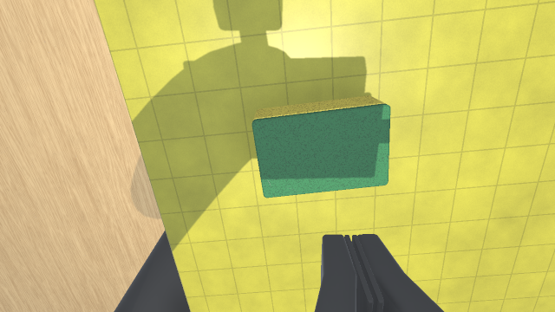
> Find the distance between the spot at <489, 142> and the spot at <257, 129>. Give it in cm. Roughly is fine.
20
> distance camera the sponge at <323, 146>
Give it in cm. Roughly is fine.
19
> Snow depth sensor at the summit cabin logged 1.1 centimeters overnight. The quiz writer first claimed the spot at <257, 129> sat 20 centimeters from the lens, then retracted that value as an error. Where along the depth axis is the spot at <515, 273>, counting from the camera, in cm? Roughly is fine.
28
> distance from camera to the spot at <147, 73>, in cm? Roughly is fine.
21
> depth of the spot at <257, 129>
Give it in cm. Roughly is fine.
18
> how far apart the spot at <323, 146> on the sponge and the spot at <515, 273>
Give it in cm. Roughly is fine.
27
